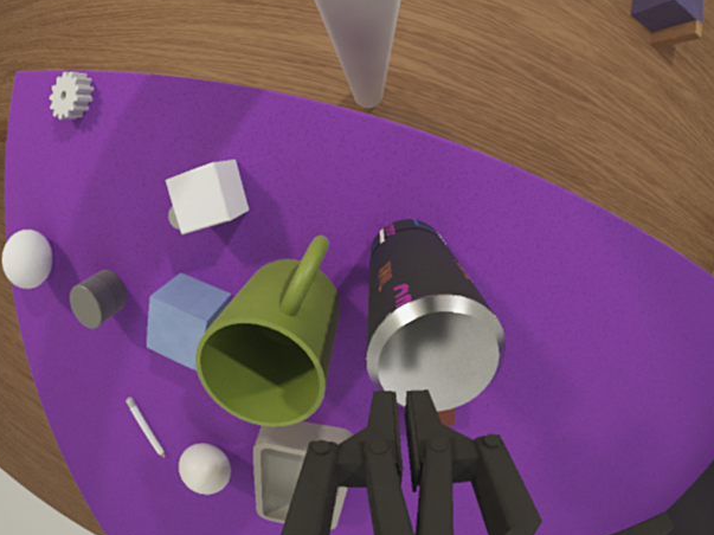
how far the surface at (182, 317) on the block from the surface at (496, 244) 0.229 m.
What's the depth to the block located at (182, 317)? 0.219 m.
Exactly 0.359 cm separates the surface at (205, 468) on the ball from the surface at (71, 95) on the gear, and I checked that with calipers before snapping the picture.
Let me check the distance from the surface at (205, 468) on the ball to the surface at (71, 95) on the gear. I think there's been a mix-up: it looks like 0.359 m, not 0.359 cm.
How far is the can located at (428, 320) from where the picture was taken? 0.114 m.
